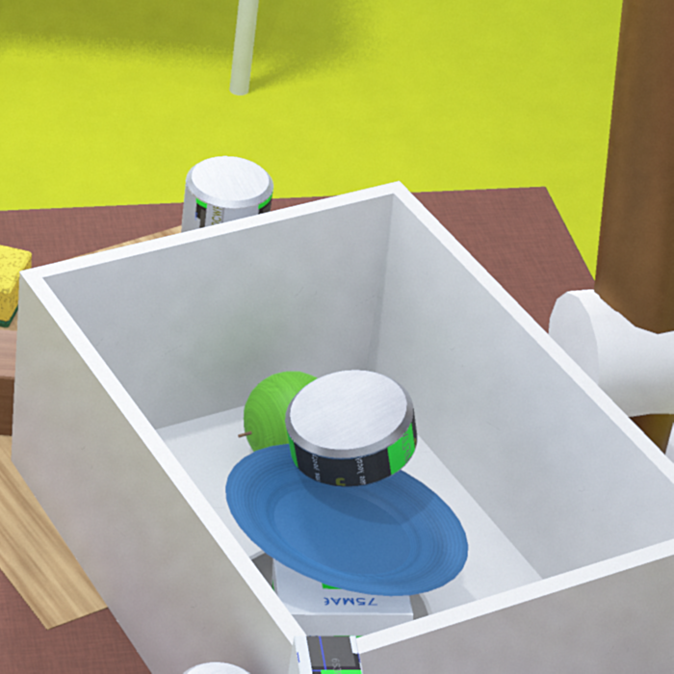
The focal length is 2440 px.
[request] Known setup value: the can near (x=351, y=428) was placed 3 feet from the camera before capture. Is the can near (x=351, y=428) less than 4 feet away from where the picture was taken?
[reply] yes
